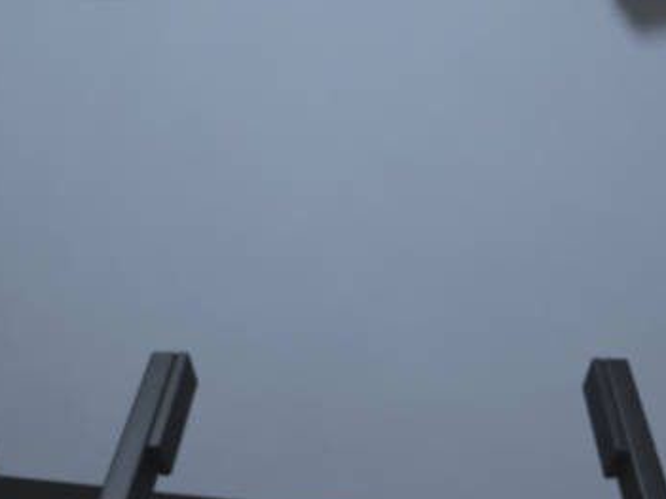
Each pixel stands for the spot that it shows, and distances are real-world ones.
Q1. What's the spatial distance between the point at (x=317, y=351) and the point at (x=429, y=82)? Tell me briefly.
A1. It's about 0.141 meters.

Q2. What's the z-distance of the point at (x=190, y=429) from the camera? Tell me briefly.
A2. Depth: 0.369 meters.

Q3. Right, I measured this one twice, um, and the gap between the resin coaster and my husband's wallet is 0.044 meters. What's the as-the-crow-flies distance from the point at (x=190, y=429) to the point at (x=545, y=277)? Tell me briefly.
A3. I'd say 0.214 meters.

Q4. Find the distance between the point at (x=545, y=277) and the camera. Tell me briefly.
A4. Approximately 0.263 meters.

